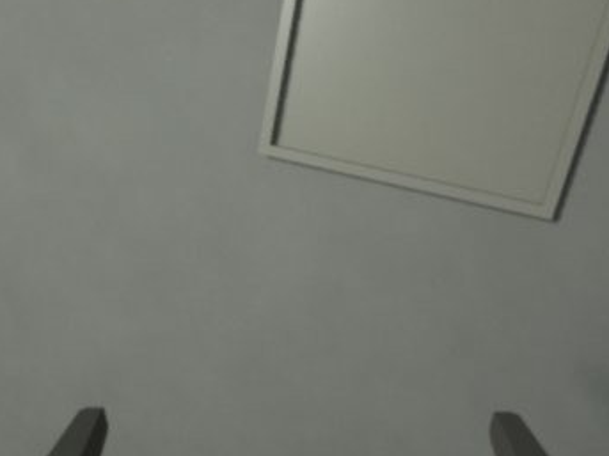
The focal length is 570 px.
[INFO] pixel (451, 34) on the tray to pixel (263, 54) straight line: 11.6 cm
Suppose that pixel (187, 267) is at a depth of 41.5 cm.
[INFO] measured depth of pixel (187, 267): 41.5 cm
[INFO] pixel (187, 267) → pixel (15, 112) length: 17.4 cm
